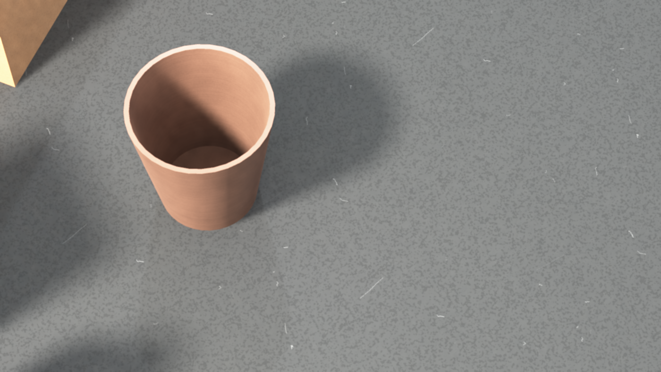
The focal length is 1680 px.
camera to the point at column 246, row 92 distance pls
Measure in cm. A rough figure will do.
103 cm or so.
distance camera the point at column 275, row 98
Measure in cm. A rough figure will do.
Roughly 112 cm from the viewpoint.
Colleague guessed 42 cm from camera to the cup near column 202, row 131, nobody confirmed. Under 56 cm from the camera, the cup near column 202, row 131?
no
